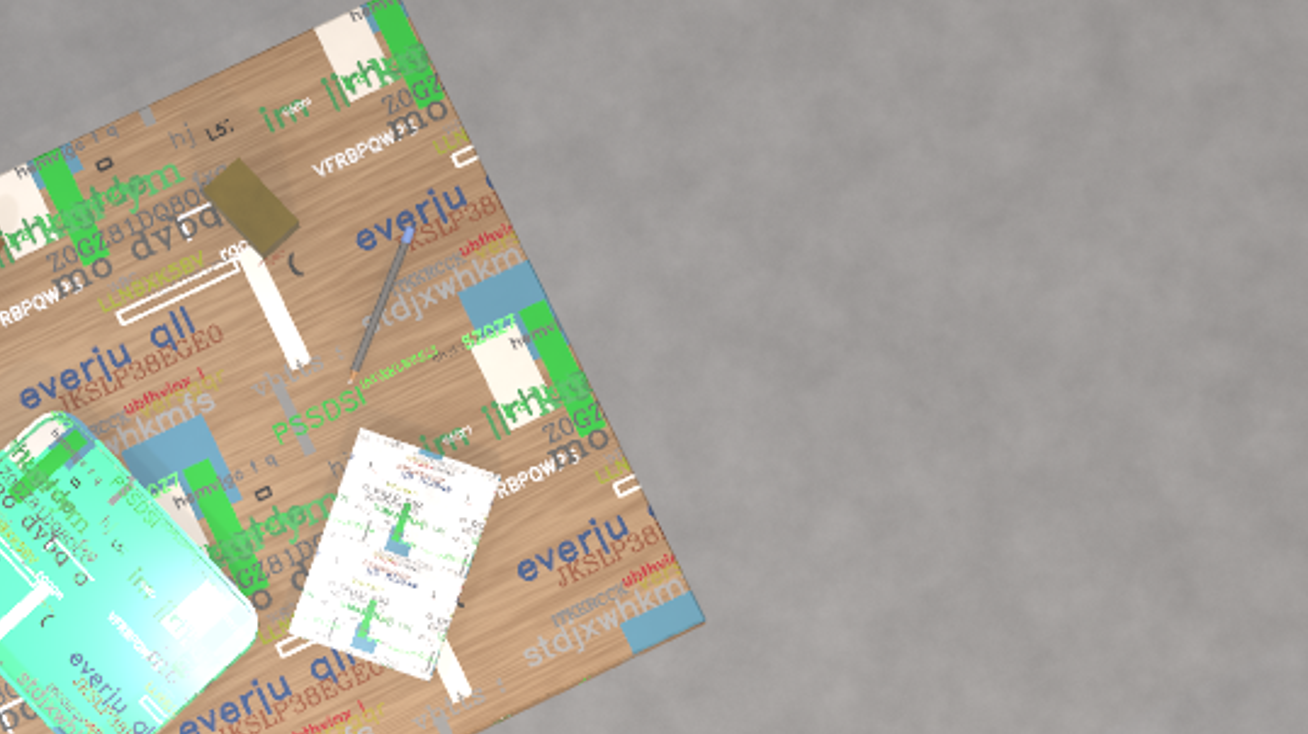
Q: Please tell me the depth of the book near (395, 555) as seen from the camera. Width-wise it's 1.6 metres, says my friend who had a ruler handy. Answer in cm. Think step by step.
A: 1.6 metres can't be right, so I'll go by the picture.
Actual size ≈ 12.2 cm
Edge pixels: (324, 529), (466, 579)
Apparent size = sqrt((466 - 324)^2 + (579 - 529)^2) = 151 px
Focal length ≈ 5980 px
Distance = focal length * actual size / apparent size = 5980 * 12.2 / 151 = 483.2 cm
